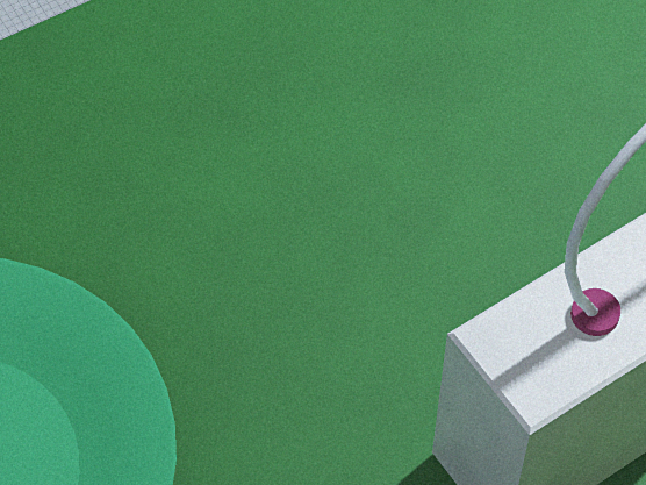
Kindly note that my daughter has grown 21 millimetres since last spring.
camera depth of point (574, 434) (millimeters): 855
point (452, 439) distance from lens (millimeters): 909
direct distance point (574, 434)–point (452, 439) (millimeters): 75
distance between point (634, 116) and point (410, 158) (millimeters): 130
